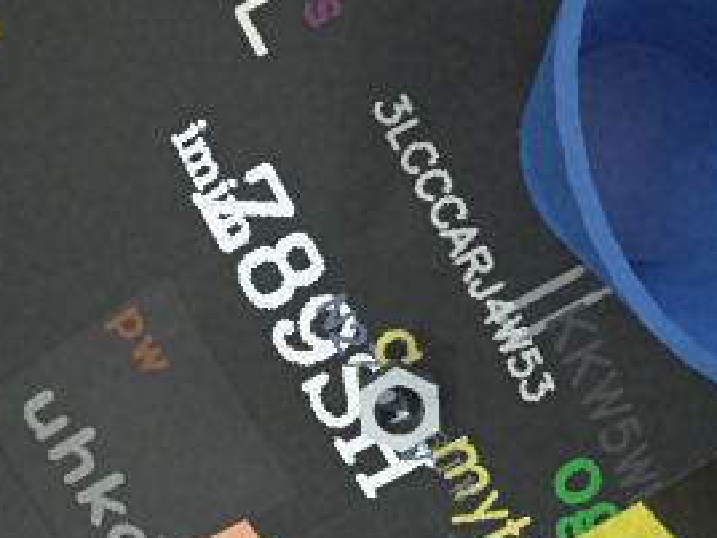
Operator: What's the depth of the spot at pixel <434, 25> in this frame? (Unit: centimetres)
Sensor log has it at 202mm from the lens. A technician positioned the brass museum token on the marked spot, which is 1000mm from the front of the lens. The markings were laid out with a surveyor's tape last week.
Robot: 20.2 cm.
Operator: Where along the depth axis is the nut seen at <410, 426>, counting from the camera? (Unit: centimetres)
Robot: 20.5 cm.
